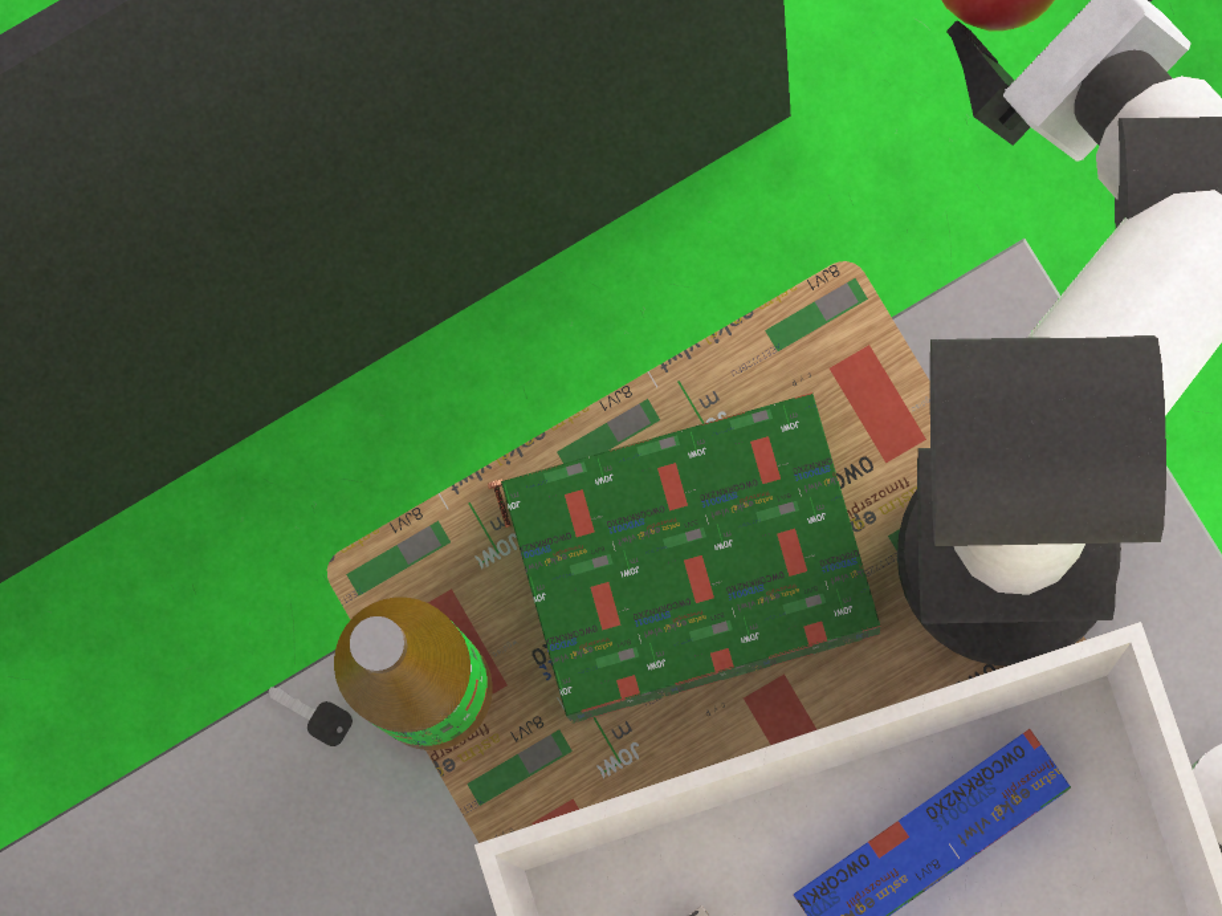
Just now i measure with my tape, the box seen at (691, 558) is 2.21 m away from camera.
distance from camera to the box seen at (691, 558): 2.21 m
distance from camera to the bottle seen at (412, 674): 2.05 m
